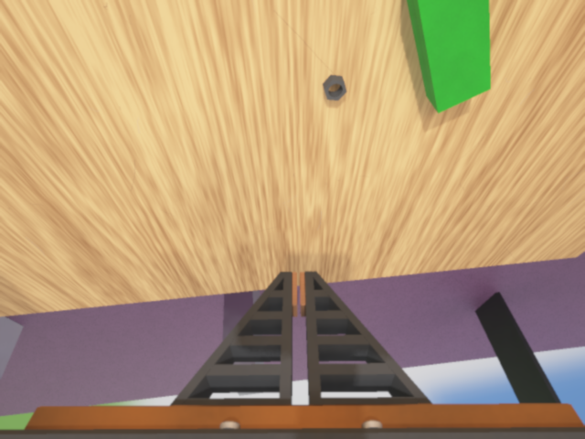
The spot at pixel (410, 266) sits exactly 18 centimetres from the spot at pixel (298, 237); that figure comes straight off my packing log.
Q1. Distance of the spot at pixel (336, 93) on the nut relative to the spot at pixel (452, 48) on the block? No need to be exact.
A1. 7 centimetres

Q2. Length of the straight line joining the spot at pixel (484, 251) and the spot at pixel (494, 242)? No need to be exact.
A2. 2 centimetres

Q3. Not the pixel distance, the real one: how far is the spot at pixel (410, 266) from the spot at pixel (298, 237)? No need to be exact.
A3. 18 centimetres

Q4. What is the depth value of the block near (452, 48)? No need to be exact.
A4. 18 centimetres

